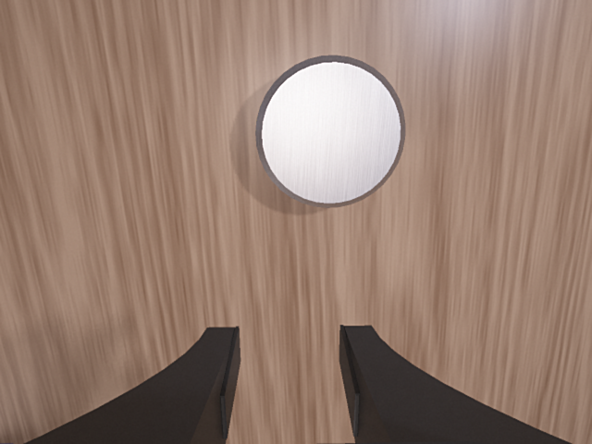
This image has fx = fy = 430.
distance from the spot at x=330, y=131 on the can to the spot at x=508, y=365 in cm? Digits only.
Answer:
23.2
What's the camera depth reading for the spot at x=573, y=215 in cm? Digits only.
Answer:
29
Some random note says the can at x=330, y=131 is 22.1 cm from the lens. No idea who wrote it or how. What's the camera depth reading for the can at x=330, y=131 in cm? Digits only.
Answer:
23.6
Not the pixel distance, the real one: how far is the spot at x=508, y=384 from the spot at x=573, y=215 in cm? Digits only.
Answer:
13.9
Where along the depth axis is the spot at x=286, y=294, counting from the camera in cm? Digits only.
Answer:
30.3
